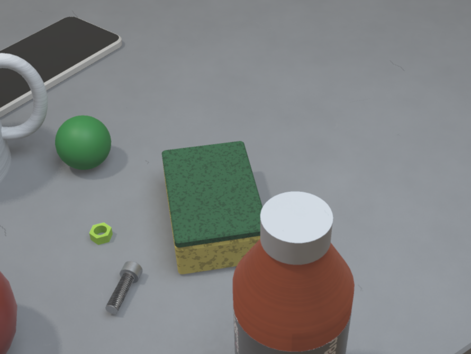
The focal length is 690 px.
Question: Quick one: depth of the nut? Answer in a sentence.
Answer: In camera coordinates, the nut has a depth of 463mm.

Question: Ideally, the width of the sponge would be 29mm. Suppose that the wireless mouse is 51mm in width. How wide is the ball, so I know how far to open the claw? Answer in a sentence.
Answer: The ball measures 39mm across.

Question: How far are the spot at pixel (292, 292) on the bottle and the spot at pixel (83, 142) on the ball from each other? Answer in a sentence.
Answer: Measured point to point, the spot at pixel (292, 292) on the bottle and the spot at pixel (83, 142) on the ball are 254mm apart.

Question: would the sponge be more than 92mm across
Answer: No.

